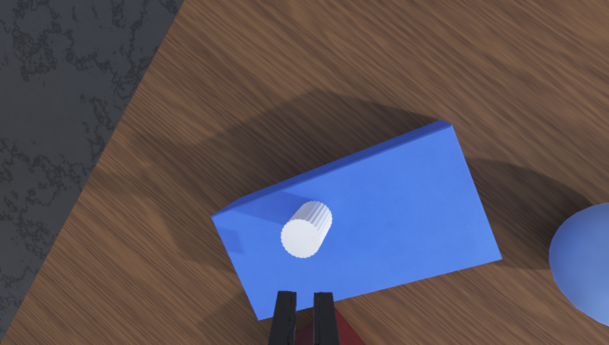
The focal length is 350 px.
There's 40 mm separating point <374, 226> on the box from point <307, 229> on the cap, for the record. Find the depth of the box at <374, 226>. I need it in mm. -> roughly 171 mm
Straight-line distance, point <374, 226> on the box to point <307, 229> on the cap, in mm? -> 40 mm
